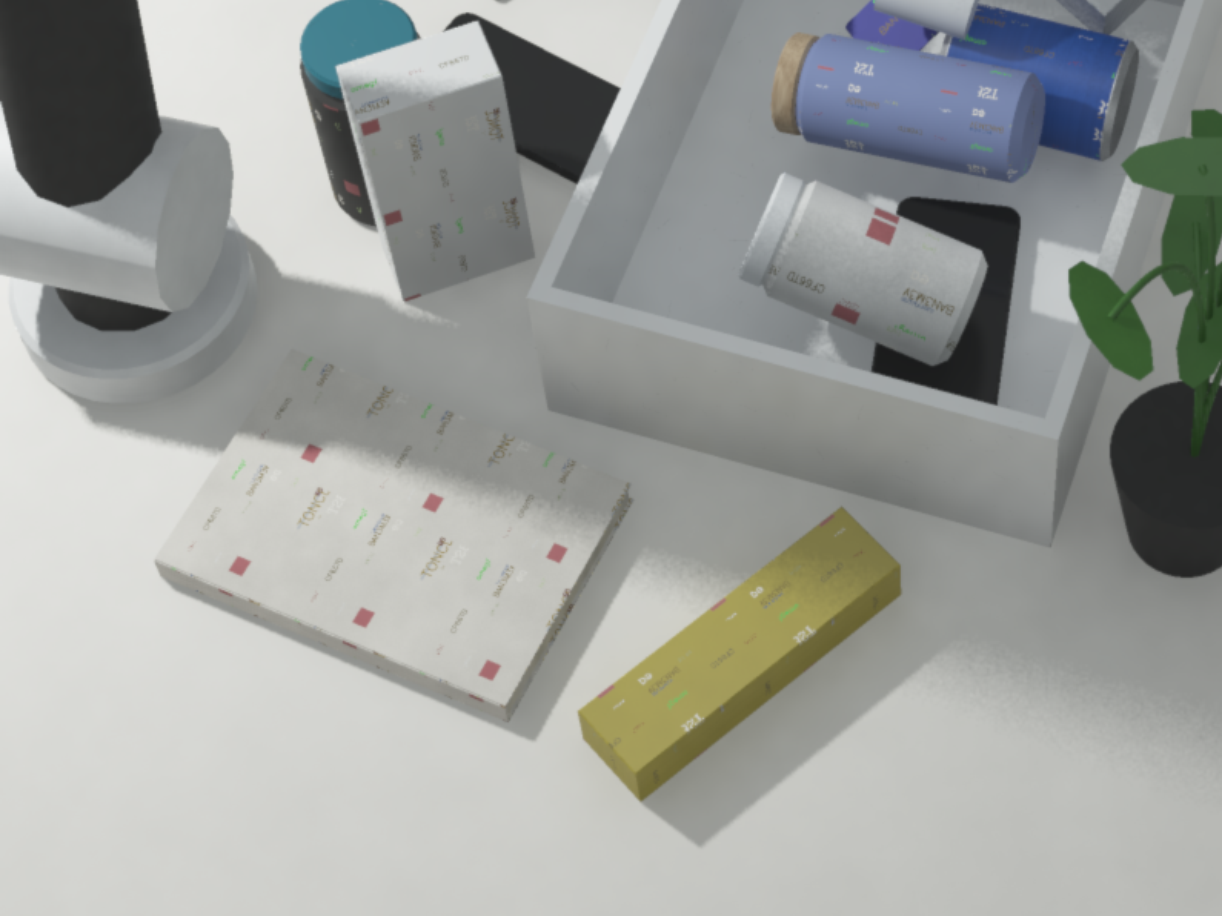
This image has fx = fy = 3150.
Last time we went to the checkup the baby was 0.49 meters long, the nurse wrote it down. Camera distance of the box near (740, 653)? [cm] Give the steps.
True size: about 18.9 cm
Edge pixels: (604, 760), (877, 543)
Size in pixels = sqrt((877 - 604)^2 + (760 - 543)^2) = 349 px
Distance = focal length * true size / size in pixels = 3150 * 18.9 / 349 = 170.6 cm
